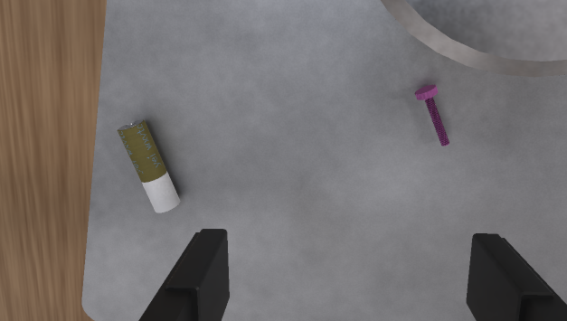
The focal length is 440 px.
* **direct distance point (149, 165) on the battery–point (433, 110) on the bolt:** 15 centimetres
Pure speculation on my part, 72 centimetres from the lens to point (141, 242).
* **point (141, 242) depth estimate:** 28 centimetres
